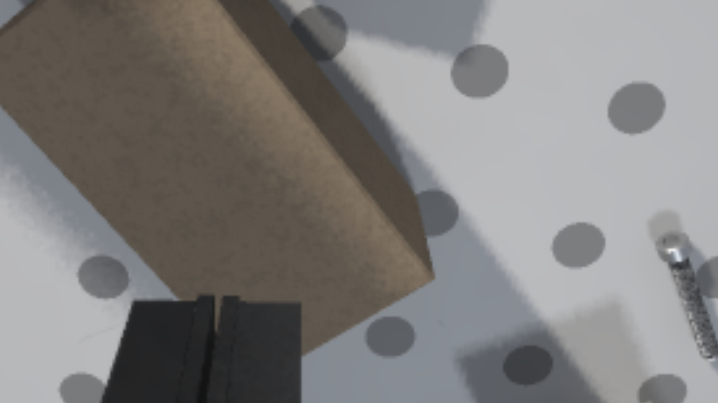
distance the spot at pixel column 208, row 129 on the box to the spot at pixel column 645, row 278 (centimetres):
12.3
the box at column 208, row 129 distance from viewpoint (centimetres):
15.8
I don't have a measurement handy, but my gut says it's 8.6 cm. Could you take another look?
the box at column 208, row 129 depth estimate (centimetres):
15.8
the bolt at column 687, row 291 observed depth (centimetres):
21.9
